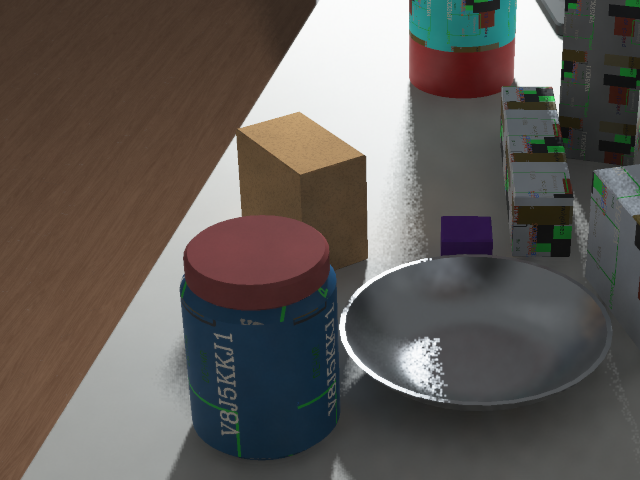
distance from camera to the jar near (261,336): 69.5 centimetres
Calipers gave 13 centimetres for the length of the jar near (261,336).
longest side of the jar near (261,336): 13 centimetres
